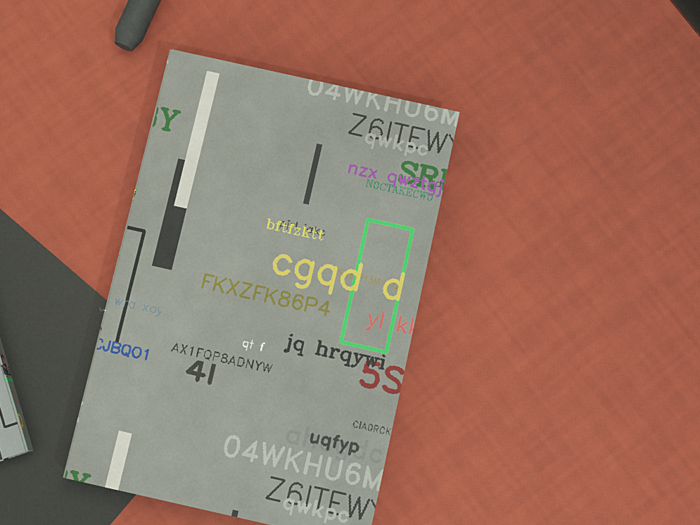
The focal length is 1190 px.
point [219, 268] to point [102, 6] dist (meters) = 0.152
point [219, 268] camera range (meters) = 0.571
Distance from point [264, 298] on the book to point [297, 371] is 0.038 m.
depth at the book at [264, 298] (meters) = 0.567
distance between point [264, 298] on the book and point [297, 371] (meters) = 0.038
